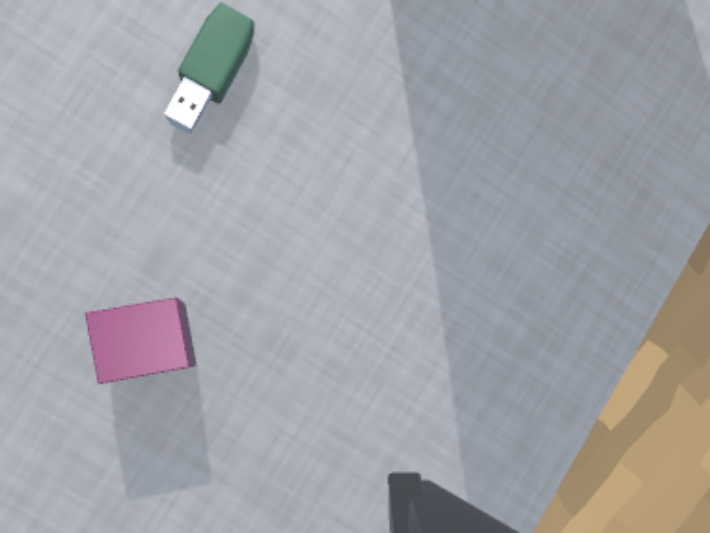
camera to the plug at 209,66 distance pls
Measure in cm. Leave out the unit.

20.1

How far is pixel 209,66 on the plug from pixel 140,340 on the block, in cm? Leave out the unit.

7.7

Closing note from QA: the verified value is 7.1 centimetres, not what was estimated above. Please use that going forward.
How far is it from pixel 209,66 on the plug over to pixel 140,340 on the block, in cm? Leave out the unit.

7.1

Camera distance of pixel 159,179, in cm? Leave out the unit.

18.8

